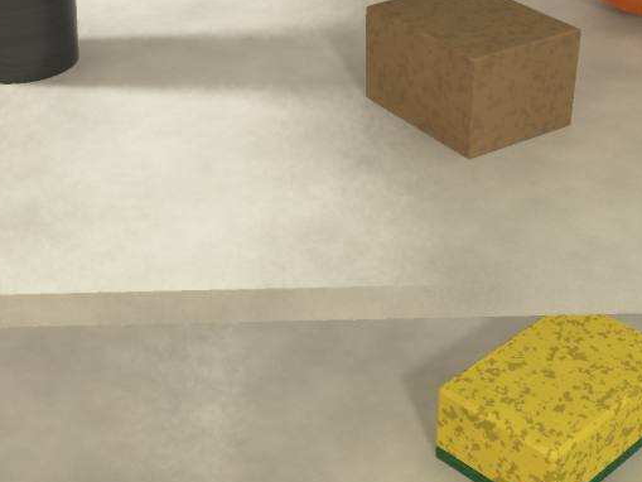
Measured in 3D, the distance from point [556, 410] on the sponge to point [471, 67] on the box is 14.9 centimetres.
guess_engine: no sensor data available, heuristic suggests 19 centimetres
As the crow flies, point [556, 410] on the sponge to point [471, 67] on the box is 14.9 centimetres.
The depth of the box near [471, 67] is 39 centimetres.
